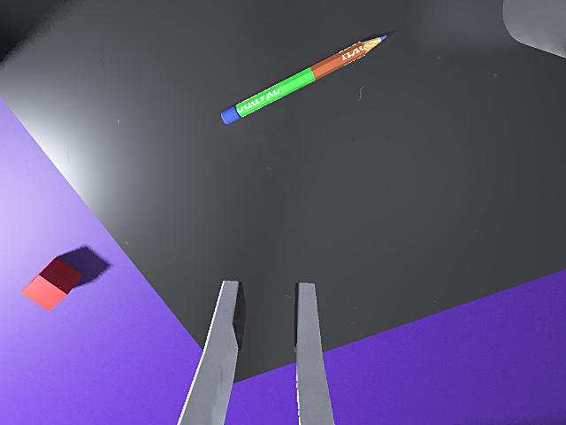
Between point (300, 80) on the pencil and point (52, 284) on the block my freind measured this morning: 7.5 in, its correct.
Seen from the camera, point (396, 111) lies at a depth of 7.9 in.
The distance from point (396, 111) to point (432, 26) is 1.7 in.
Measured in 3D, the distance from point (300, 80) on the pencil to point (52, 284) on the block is 7.5 in.
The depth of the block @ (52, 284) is 9 in.
